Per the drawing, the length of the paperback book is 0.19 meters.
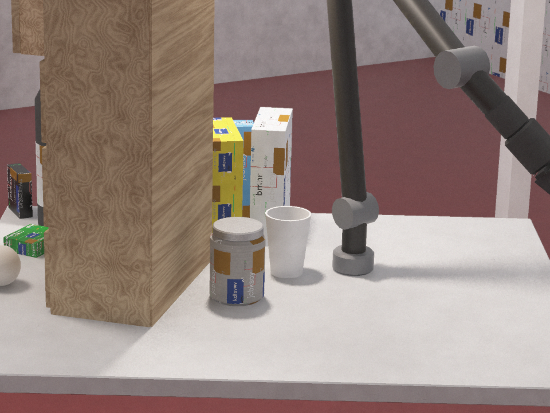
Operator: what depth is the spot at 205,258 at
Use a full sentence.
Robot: The camera is separated from the spot at 205,258 by 2.57 meters.
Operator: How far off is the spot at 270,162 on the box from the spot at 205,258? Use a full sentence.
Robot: The 3D distance between the spot at 270,162 on the box and the spot at 205,258 comes to 0.21 meters.
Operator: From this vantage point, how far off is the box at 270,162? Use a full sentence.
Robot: The depth of the box at 270,162 is 2.63 meters.
